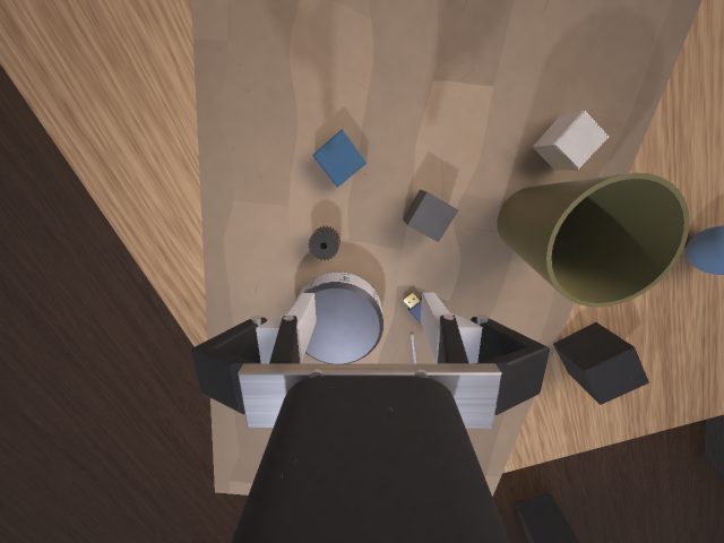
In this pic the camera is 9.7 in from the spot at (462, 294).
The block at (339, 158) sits 7.7 in from the camera.
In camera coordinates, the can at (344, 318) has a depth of 8.6 in.
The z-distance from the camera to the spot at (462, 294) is 9.7 in.
